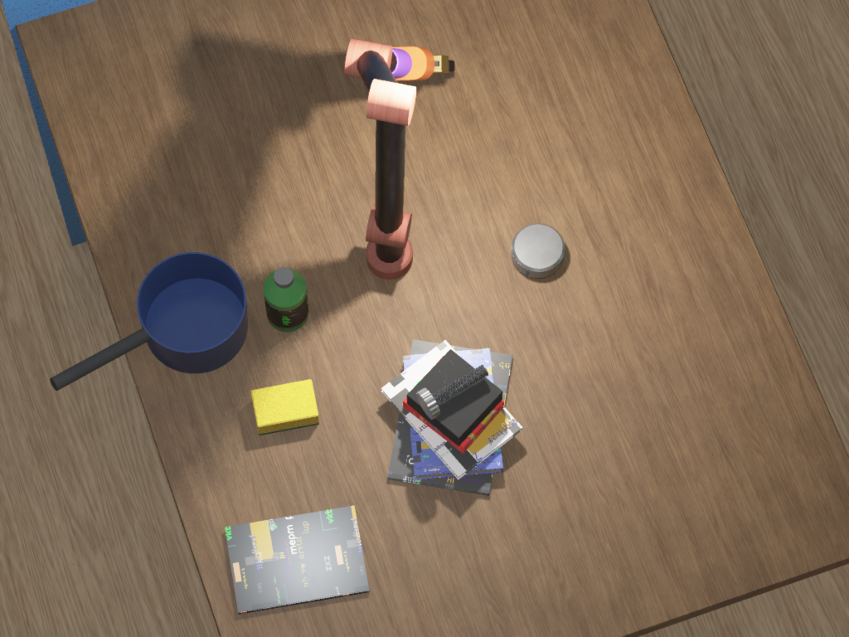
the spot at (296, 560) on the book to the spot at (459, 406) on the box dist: 34 centimeters
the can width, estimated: 8 centimeters
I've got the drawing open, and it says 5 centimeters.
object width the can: 5 centimeters
